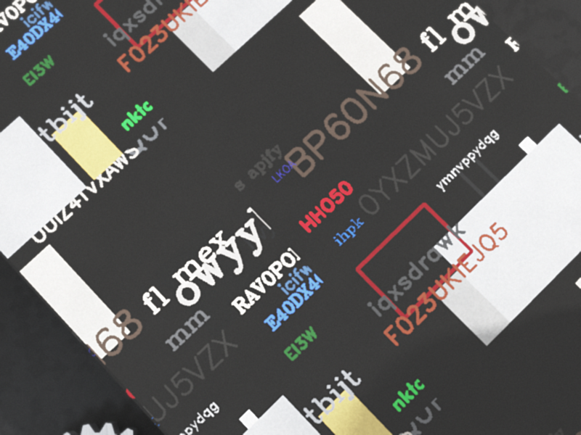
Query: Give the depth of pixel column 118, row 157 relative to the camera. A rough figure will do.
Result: around 0.26 metres
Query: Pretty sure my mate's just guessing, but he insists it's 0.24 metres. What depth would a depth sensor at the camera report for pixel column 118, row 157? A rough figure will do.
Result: around 0.26 metres
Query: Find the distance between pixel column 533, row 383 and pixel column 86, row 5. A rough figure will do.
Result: around 0.18 metres
